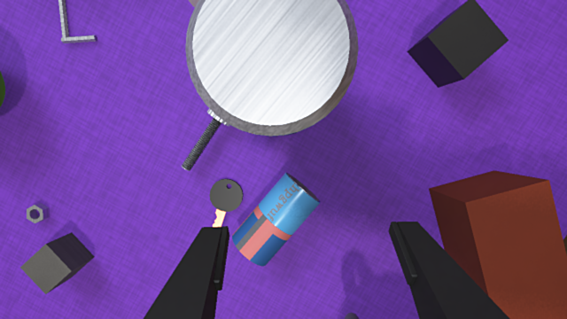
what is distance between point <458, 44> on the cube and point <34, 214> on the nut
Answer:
Around 331 mm.
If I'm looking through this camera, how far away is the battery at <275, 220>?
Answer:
Somewhere near 211 mm.
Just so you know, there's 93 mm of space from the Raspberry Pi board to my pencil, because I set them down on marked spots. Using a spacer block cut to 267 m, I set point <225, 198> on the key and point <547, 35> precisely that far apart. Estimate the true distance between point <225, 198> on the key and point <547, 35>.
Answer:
That 267 m doesn't fit this picture. I'd estimate 267 mm.
